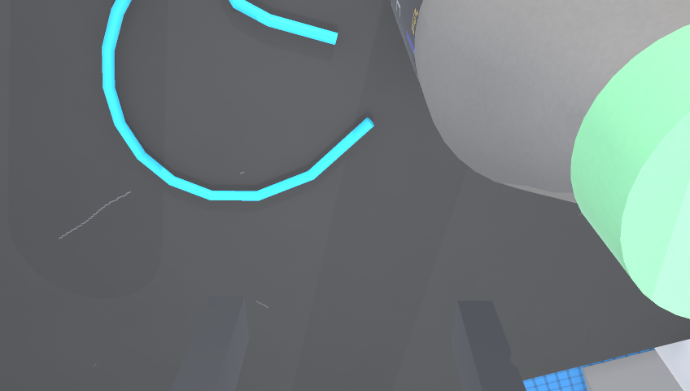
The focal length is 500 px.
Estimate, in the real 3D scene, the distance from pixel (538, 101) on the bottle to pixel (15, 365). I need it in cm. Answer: 36.1 cm
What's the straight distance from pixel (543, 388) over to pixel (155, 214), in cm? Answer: 174 cm
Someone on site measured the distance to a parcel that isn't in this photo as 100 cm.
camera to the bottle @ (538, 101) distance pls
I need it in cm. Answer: 6.7 cm
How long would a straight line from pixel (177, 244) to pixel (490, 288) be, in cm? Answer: 17.2 cm
